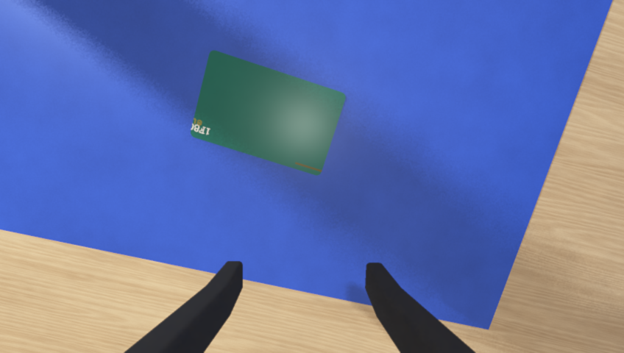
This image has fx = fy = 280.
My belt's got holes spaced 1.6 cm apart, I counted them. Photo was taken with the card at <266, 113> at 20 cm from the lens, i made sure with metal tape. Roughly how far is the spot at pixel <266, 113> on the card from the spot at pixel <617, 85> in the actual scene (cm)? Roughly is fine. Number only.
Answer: 25
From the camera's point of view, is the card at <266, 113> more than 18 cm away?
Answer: Yes
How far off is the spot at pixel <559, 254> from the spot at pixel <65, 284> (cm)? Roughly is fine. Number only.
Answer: 39
